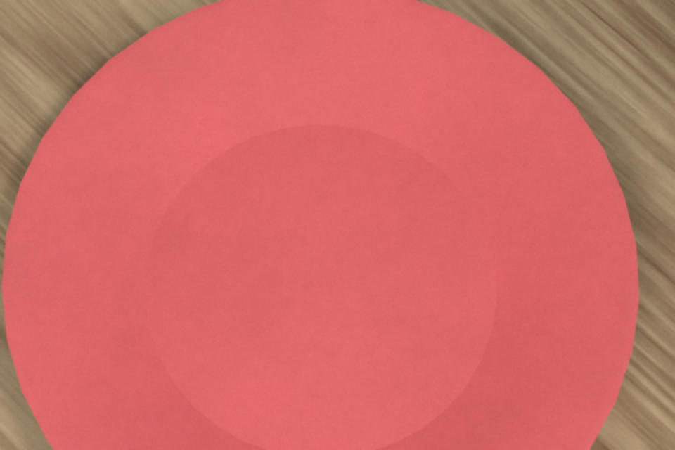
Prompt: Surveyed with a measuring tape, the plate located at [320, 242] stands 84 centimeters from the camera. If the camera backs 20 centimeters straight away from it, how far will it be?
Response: 104 centimeters

